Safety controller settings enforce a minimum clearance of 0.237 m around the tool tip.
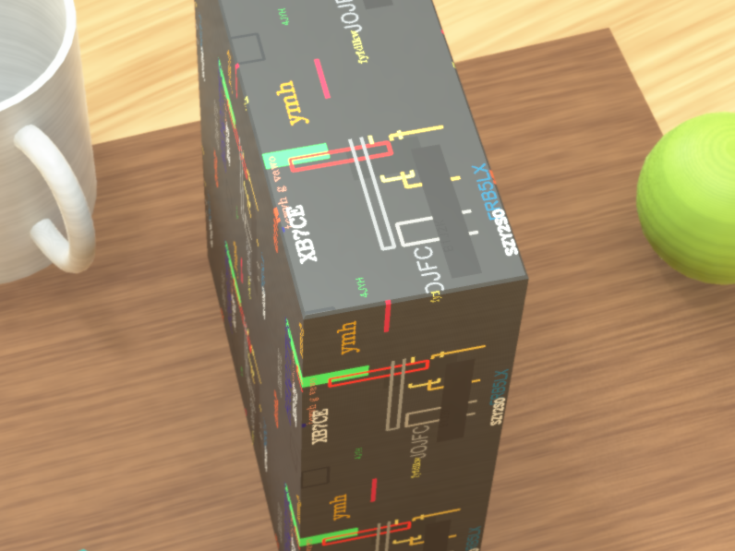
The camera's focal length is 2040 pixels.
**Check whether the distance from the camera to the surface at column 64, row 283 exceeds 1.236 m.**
No.

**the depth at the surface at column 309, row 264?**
0.56 m from the camera.

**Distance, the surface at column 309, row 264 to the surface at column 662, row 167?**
0.255 m or so.

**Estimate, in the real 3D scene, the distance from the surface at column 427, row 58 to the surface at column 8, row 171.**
0.207 m

